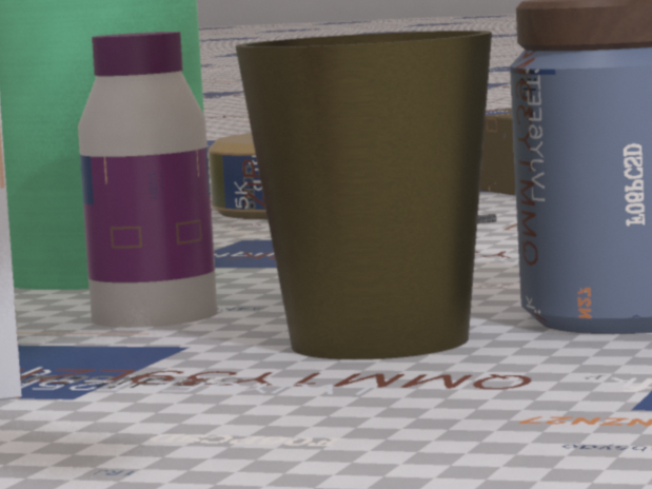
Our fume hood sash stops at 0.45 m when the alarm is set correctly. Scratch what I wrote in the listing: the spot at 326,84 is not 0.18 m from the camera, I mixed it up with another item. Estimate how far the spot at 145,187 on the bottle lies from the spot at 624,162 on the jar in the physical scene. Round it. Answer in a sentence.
I'd say 0.17 m.

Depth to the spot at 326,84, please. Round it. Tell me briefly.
0.64 m, roughly.

